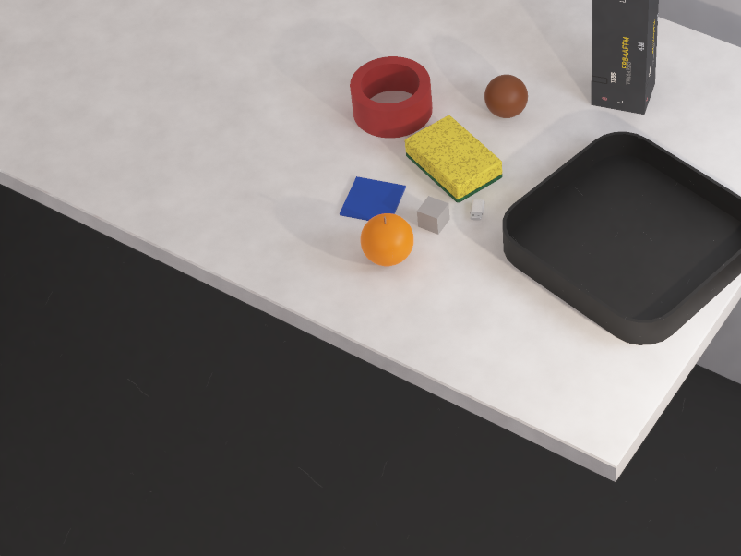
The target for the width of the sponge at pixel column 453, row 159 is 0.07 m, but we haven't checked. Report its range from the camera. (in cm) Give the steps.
True span ≈ 7.9 cm
Opposite edges: (433, 180), (473, 136)
Span in pixels = √((473 - 433)² + (180 - 136)²) = 59 px
Focal length ≈ 1810 px
Depth = focal length · true span / span in pixels = 1810 · 7.9 / 59 = 242.4 cm
